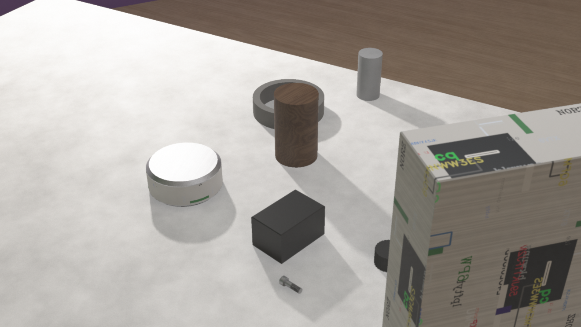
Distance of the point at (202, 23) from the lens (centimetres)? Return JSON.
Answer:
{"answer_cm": 315.1}
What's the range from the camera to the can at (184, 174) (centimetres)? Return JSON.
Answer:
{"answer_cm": 82.3}
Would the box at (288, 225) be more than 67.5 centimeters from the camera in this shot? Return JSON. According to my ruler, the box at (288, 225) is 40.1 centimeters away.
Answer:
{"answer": false}
